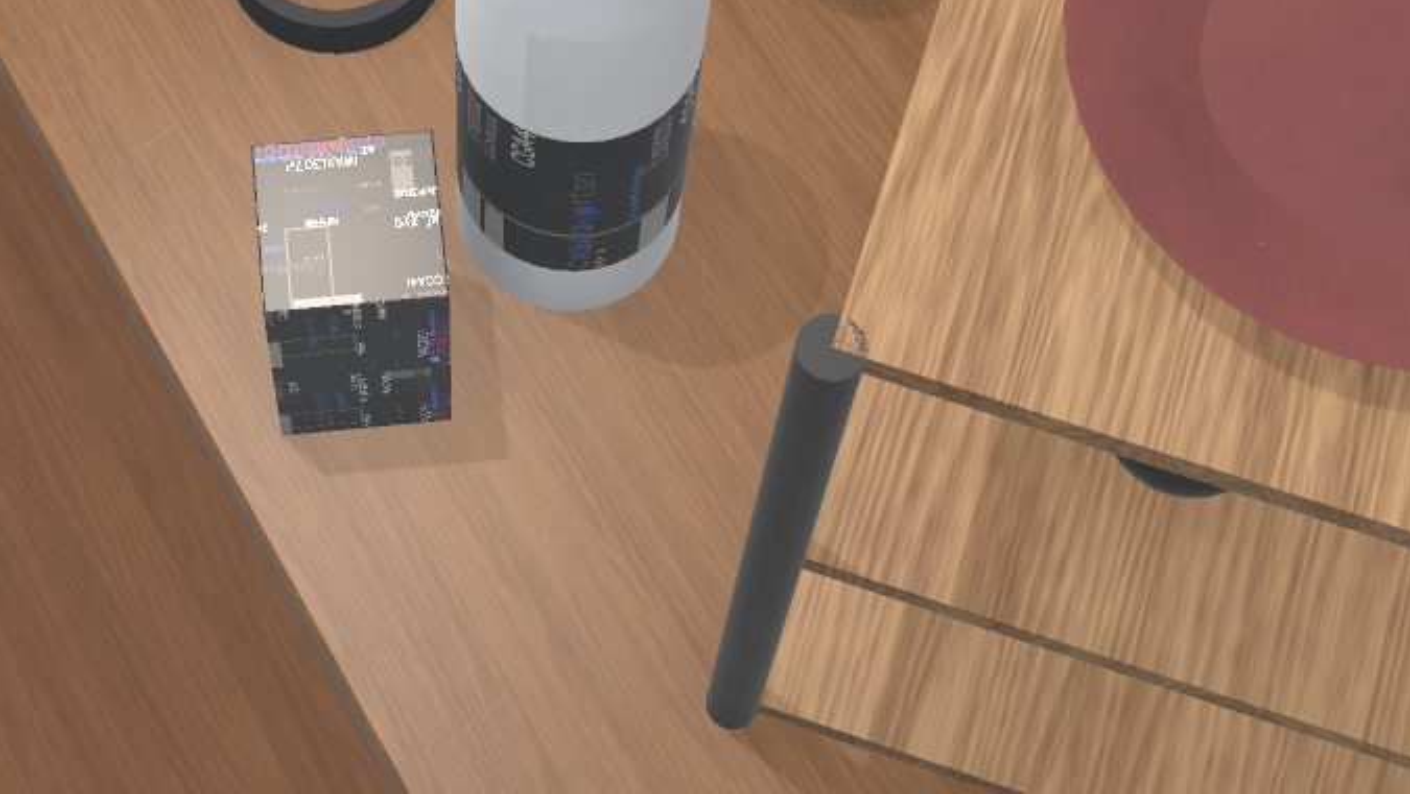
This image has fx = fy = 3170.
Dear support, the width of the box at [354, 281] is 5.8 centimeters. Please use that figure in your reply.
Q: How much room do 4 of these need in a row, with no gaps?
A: Going by the figure you gave, it's 23.2 centimeters.
